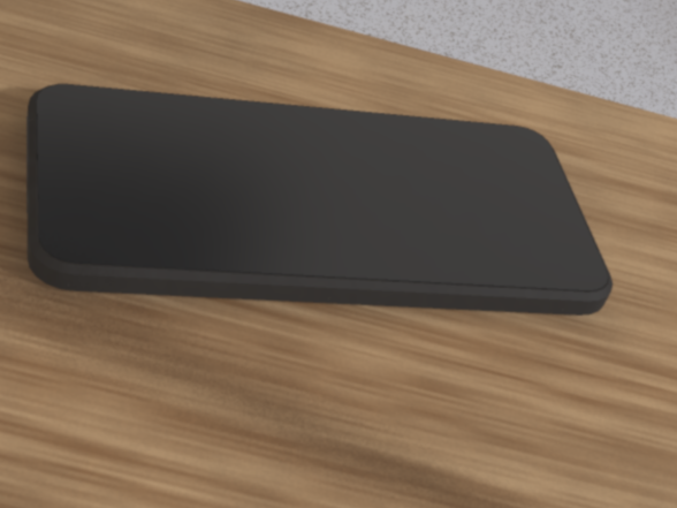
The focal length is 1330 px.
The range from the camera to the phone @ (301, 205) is 32.1 cm.
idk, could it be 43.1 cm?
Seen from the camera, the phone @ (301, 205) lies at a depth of 32.1 cm.
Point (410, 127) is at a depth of 35.6 cm.
